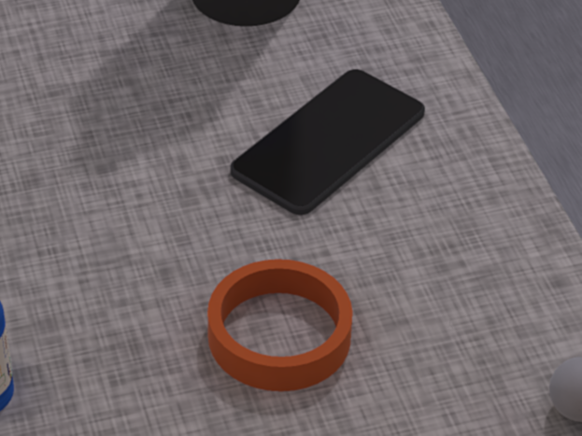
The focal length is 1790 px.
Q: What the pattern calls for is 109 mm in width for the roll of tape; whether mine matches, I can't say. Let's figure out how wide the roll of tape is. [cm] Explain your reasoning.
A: Depth ≈ 113.7 cm
Opposite edges: (207, 325), (351, 325)
Apparent span = 351 − 207 = 144 px
Actual span = depth × apparent span / focal length = 113.7 × 144 / 1790 = 9.1 cm
